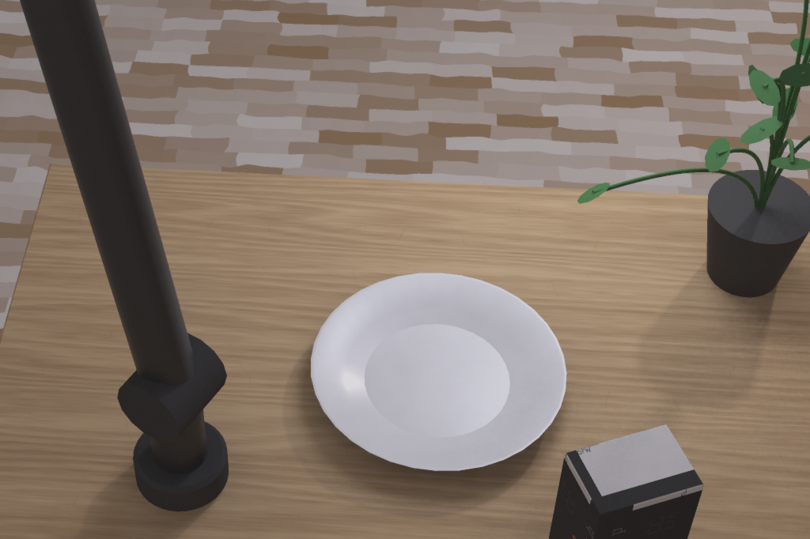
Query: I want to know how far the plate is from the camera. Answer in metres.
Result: 1.43 metres
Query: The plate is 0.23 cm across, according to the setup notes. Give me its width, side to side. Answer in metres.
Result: It looks closer to 0.23 metres, so I'd double-check that 0.23 cm.
